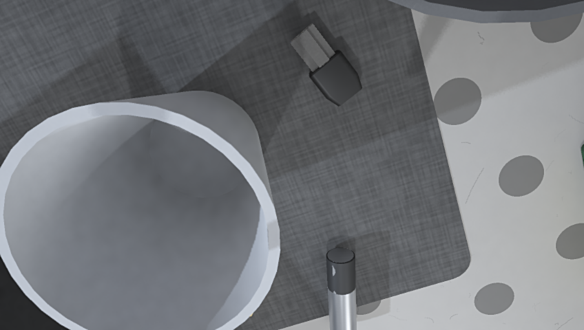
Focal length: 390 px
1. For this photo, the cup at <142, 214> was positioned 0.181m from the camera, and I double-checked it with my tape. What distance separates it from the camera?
That's given as 0.181m.
